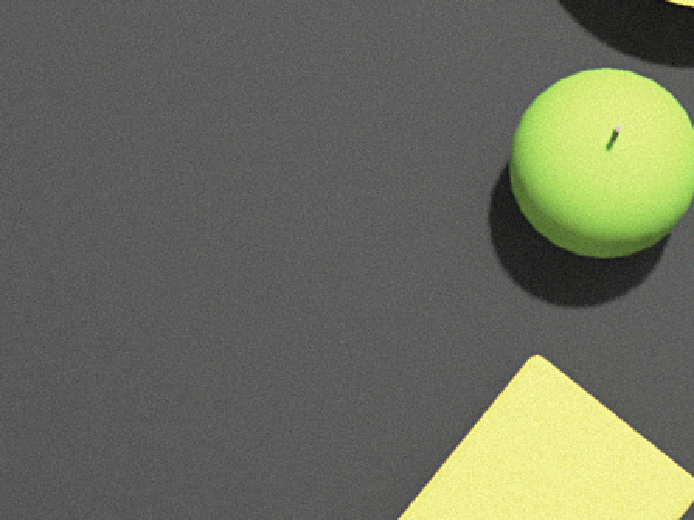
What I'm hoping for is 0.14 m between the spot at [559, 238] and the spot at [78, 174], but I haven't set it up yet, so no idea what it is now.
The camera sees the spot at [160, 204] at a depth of 0.54 m.
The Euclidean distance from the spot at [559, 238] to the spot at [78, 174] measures 0.18 m.
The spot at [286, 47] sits 0.55 m from the camera.
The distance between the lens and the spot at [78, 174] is 0.54 m.
